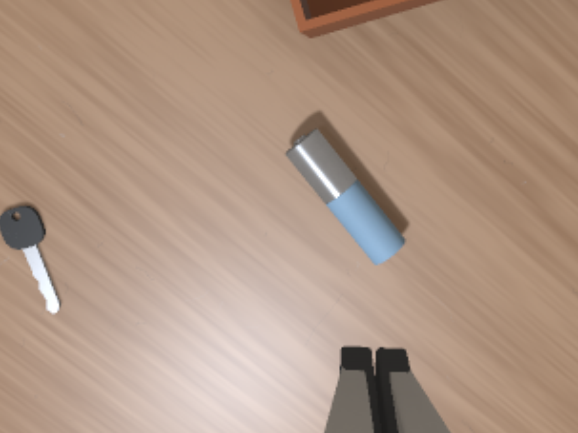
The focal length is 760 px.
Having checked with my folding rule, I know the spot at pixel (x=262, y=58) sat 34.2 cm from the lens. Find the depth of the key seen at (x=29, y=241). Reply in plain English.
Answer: Measured from the camera, the key seen at (x=29, y=241) is 36.3 cm away.
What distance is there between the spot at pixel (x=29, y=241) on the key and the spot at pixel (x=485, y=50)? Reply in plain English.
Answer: Measured point to point, the spot at pixel (x=29, y=241) on the key and the spot at pixel (x=485, y=50) are 22.5 cm apart.
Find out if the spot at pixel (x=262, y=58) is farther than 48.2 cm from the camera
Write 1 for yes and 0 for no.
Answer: 0
